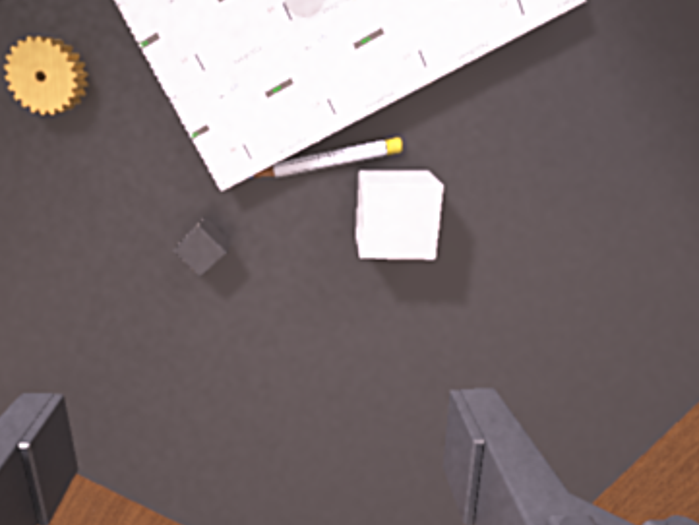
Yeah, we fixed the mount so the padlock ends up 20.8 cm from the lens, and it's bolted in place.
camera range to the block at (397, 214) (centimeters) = 37.3
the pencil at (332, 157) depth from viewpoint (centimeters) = 39.8
